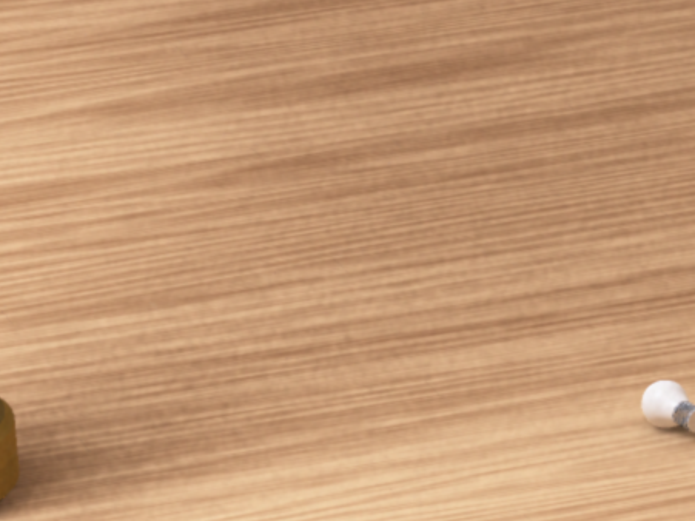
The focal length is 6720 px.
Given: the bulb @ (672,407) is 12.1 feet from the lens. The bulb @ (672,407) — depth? 12.1 feet
